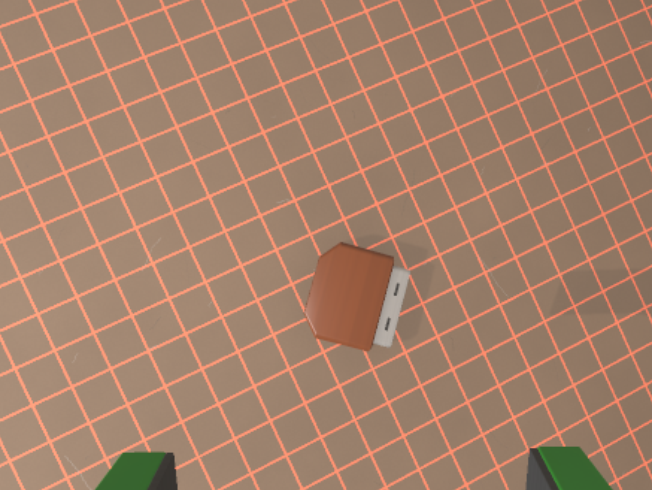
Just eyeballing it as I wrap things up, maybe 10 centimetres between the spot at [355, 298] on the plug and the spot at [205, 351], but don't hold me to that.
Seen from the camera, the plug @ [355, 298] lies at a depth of 19.9 centimetres.
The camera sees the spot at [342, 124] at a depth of 21.3 centimetres.
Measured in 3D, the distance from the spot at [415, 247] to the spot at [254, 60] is 9.6 centimetres.
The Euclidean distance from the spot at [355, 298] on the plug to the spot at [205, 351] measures 6 centimetres.
